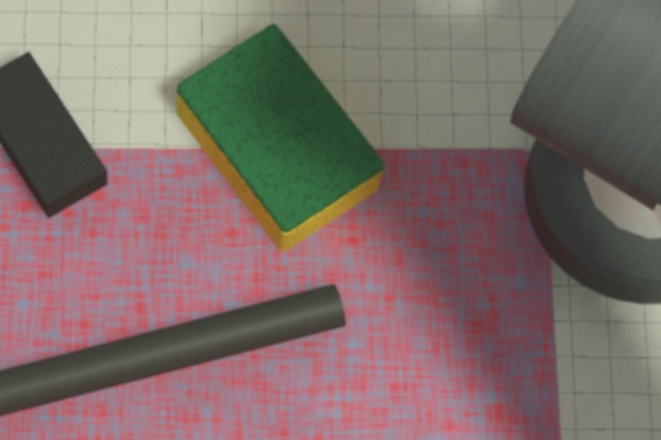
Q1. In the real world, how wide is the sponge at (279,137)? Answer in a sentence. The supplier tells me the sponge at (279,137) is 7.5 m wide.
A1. It looks closer to 7.5 centimetres, so I'd double-check that 7.5 m.

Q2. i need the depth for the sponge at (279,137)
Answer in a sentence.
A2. It's 114.5 centimetres away.

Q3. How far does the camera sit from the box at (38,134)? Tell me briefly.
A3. Roughly 116.3 centimetres.

